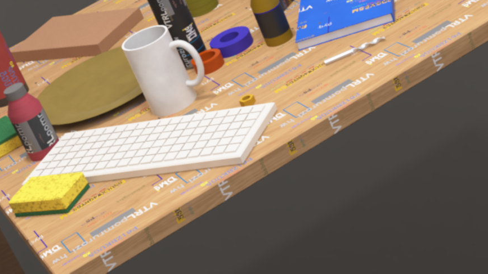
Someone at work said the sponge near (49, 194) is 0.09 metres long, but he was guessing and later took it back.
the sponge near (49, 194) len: 0.1 metres
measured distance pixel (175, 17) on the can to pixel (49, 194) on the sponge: 0.37 metres
